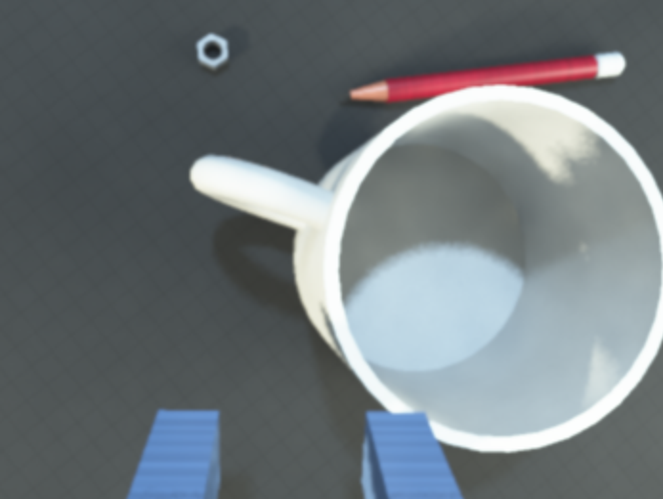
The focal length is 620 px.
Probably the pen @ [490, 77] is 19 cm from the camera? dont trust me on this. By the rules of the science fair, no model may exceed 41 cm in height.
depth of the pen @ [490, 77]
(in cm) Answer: 21.8
